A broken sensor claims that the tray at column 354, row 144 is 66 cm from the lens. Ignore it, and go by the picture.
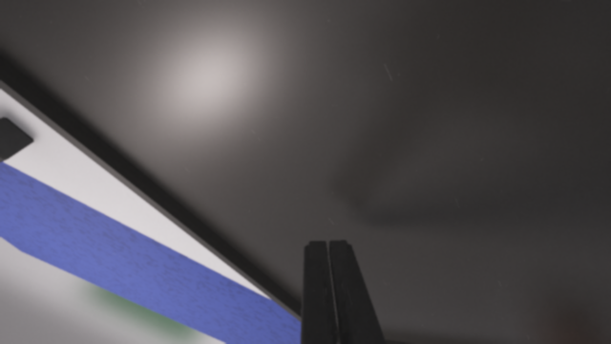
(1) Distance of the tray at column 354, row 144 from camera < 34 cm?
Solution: yes
